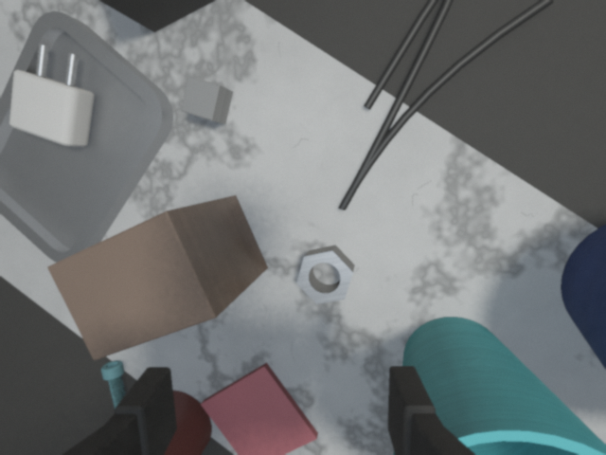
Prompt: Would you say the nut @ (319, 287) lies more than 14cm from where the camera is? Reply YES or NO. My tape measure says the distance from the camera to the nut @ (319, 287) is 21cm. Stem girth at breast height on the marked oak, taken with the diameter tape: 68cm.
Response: YES

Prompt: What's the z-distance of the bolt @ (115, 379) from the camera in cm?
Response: about 25.7cm

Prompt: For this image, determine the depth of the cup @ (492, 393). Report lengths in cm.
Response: about 12.2cm

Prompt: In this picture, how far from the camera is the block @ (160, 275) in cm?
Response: about 15.3cm

